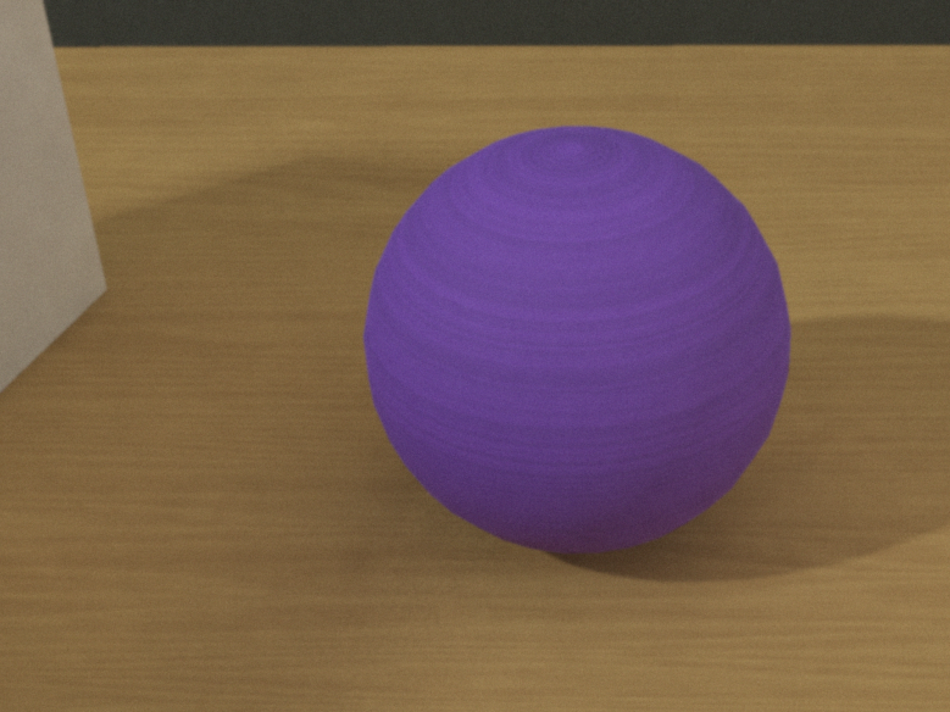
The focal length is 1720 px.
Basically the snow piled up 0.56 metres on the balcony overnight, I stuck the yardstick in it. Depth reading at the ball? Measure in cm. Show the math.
True size ≈ 6.3 cm
Endpoints: (394, 446), (759, 233)
Size in pixels = √((759 − 394)² + (446 − 233)²) = 423 px
Depth = focal length × true size / size in pixels = 1720 × 6.3 / 423 = 25.6 cm
